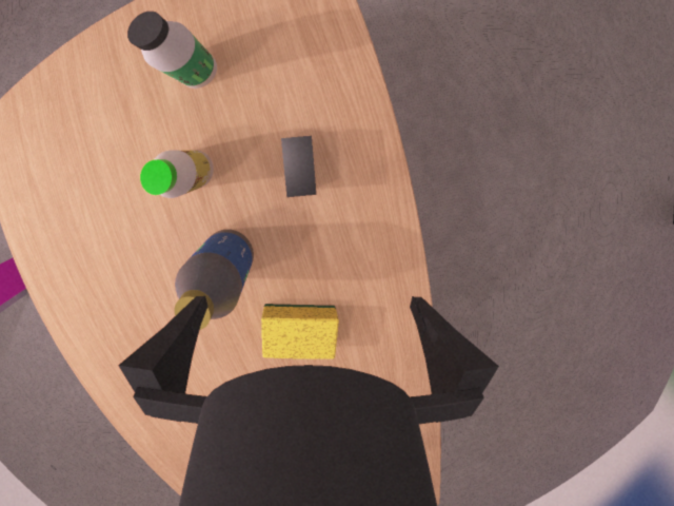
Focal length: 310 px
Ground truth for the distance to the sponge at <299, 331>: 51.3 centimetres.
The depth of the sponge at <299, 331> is 51.3 centimetres.
